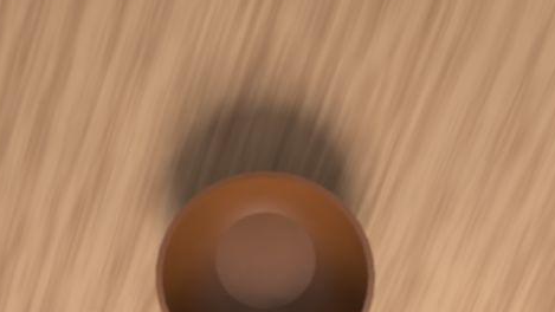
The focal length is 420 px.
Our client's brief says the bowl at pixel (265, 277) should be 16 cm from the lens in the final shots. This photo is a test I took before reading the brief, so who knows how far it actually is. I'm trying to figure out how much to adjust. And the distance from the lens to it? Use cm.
21.2 cm or so.
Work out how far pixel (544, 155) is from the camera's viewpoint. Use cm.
Approximately 21.5 cm.
